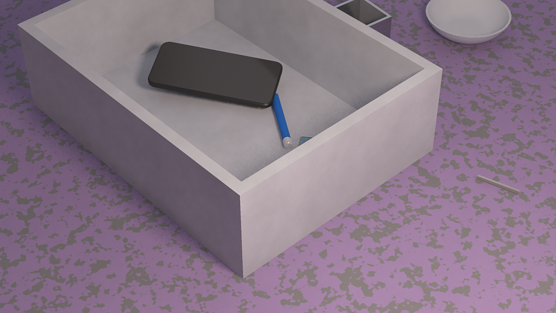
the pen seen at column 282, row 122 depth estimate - 125.7 centimetres
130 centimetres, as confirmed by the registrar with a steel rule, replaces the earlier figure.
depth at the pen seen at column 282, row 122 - 130 centimetres
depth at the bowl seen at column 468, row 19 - 148.6 centimetres
